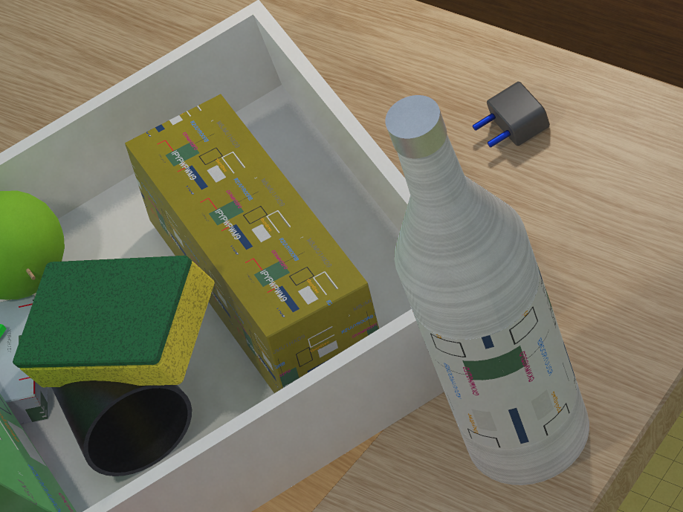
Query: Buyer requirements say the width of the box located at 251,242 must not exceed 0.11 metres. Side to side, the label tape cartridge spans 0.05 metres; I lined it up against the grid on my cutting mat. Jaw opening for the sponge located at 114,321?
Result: Around 0.08 metres across.
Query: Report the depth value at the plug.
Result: Estimated at 2.03 metres.
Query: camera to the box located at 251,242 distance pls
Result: I'd estimate 1.94 metres.
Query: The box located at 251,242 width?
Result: roughly 0.08 metres
